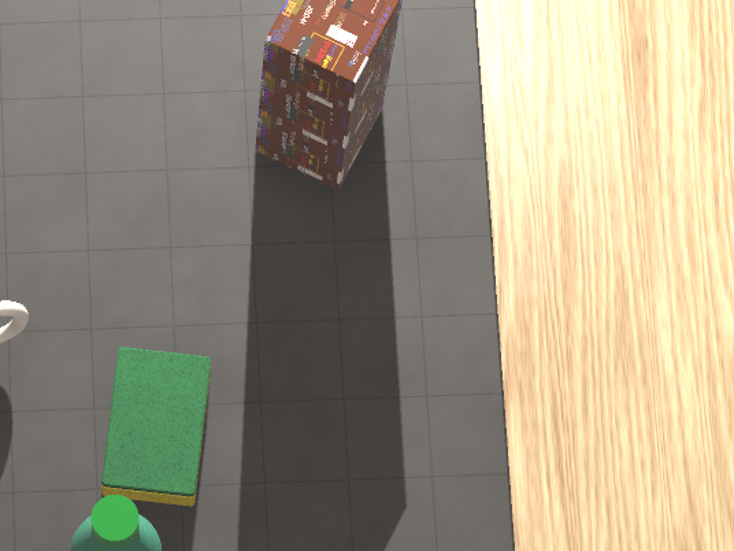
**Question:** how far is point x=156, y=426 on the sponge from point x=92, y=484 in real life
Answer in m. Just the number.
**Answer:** 0.06

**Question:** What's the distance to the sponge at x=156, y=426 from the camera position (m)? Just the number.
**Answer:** 2.42

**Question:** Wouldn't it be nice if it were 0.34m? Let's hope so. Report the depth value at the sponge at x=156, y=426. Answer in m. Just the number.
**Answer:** 2.42

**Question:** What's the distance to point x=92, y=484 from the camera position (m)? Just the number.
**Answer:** 2.44

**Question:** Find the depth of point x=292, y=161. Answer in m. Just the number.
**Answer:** 2.51

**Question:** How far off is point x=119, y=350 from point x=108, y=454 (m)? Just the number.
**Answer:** 0.08

